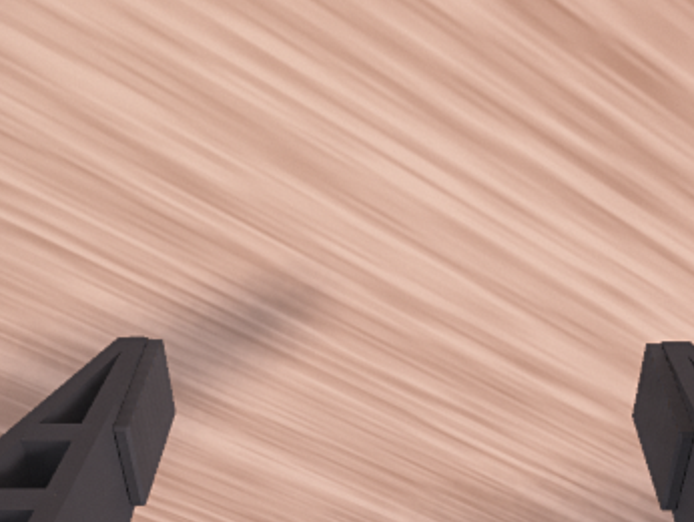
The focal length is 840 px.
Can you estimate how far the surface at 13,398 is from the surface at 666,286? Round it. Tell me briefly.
Estimated: 17cm.
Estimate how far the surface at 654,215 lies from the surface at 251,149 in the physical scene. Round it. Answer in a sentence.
I get 9cm.
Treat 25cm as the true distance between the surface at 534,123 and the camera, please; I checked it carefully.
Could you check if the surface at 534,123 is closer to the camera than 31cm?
yes
